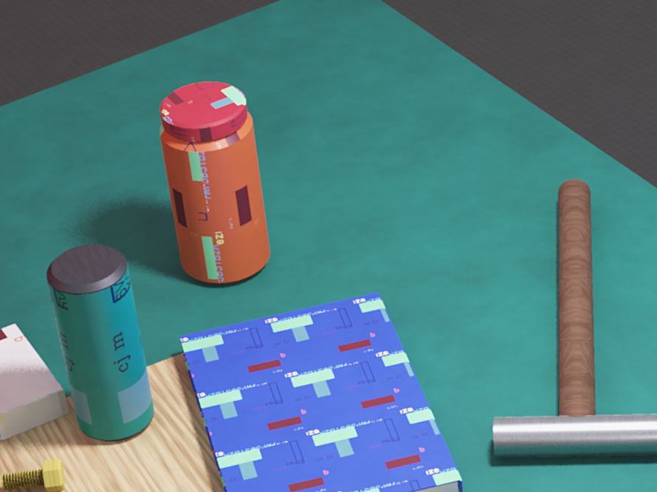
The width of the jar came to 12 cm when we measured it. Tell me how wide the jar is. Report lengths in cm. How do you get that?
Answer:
Physical size = 12.0 cm (as stated)
Answer: 12.0 cm
